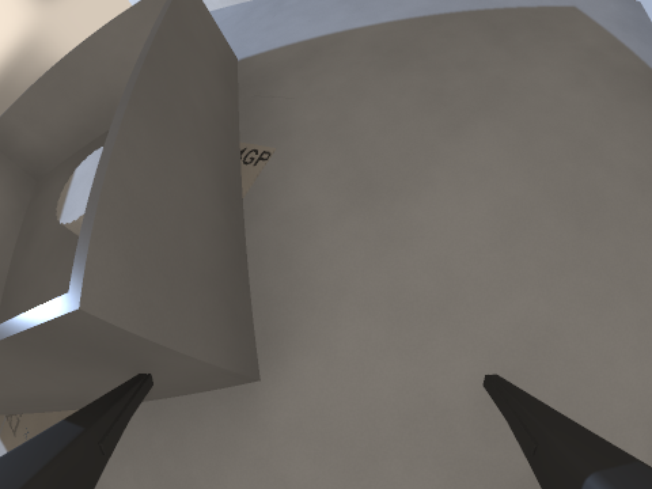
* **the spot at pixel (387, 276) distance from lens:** 13 cm.
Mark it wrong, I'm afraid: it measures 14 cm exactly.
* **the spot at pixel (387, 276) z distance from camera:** 14 cm.
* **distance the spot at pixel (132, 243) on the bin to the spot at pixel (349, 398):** 9 cm.
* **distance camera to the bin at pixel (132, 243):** 9 cm.
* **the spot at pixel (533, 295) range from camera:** 12 cm.
